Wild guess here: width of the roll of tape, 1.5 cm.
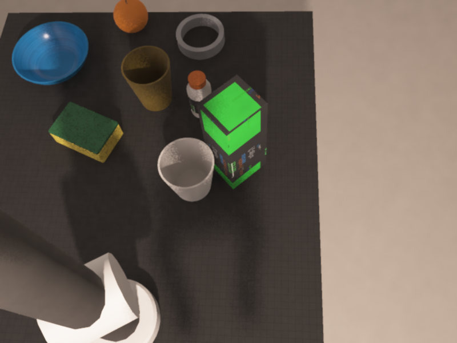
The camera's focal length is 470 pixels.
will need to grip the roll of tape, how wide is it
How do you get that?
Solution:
Distance from the camera ≈ 91.6 cm
Endpoints: (177, 39), (224, 34)
Size in the image = √((224 - 177)² + (39 - 34)²) = 47 px
Real size = distance from the camera × size in the image / focal length = 91.6 × 47 / 470 = 9.2 cm
